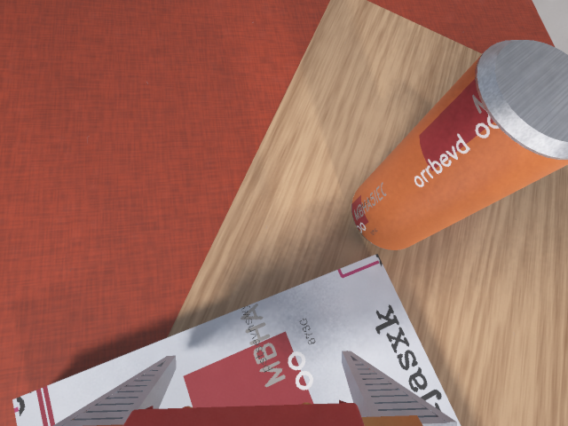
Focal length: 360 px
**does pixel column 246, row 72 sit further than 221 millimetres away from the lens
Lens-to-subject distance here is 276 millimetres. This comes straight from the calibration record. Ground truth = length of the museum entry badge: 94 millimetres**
yep

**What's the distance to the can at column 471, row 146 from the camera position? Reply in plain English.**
It's 140 millimetres away.

